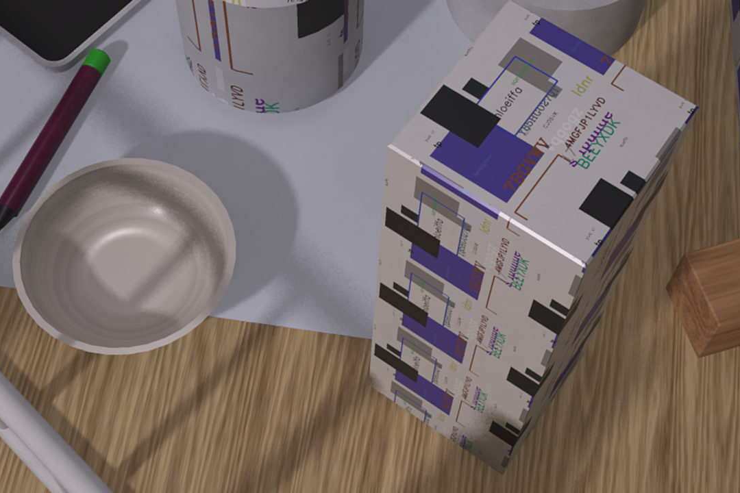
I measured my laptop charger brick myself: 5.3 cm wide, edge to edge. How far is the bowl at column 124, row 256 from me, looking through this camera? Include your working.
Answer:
Physical size ≈ 9.2 cm
Opposite edges: (13, 256), (235, 256)
Size in pixels = 235 - 13 = 222 px
Focal length ≈ 1280 px
Depth = focal length * physical size / size in pixels = 1280 * 9.2 / 222 = 53.0 cm
